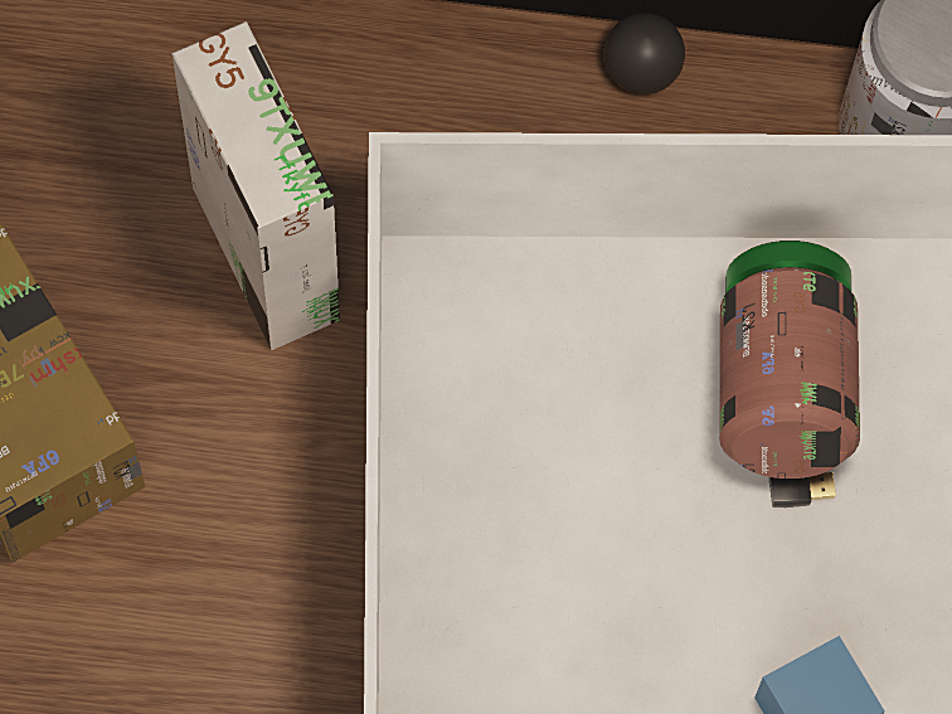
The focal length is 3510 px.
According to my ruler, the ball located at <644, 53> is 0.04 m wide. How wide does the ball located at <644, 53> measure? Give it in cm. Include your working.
Real span ≈ 4.0 cm (given)
No estimate is needed, so the answer is 4.0 cm.
